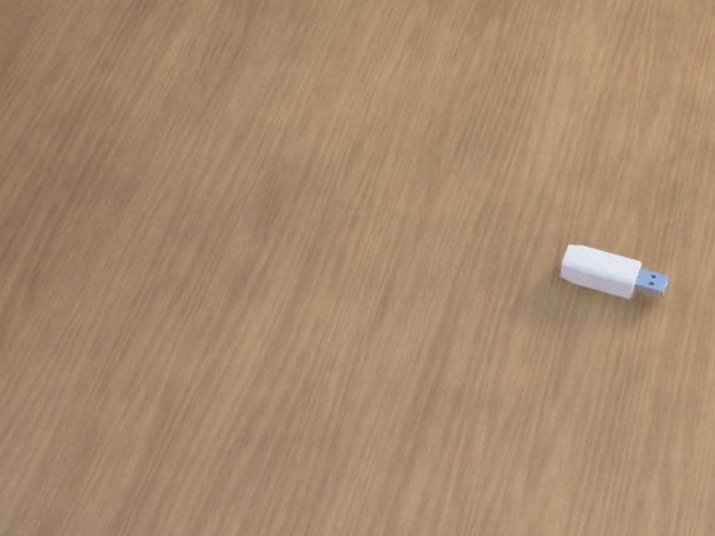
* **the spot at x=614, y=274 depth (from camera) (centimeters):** 47.6
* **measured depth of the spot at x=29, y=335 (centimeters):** 49.7
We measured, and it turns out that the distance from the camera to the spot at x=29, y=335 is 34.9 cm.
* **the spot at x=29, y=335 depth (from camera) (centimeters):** 34.9
